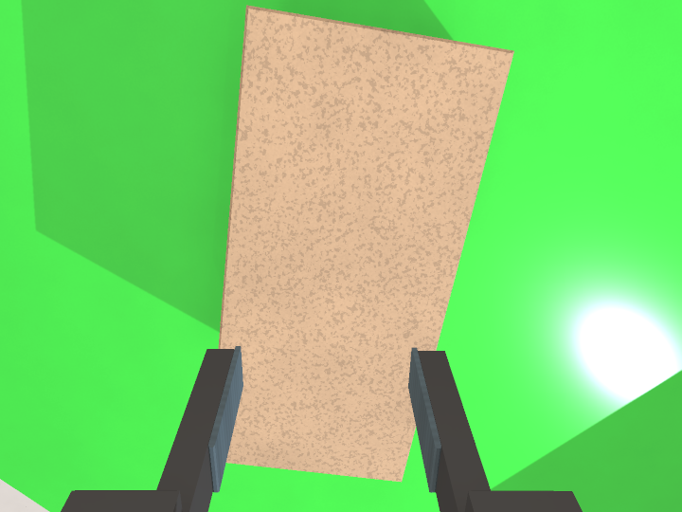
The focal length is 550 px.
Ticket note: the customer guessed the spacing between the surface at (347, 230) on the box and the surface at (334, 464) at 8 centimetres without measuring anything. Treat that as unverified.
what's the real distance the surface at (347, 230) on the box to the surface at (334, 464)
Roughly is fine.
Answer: About 10 centimetres
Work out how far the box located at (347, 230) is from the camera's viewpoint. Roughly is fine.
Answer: About 18 centimetres
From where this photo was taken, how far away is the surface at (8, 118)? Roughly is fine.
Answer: About 25 centimetres
